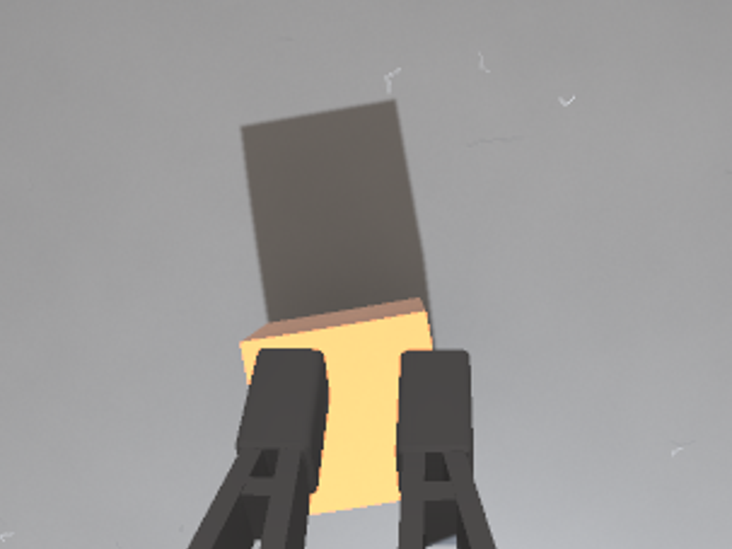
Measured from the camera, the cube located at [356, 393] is 5.1 inches away.
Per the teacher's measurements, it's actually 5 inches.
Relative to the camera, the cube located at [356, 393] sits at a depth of 5 inches.
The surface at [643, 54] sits 5.9 inches from the camera.
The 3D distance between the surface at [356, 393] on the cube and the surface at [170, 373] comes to 1.8 inches.
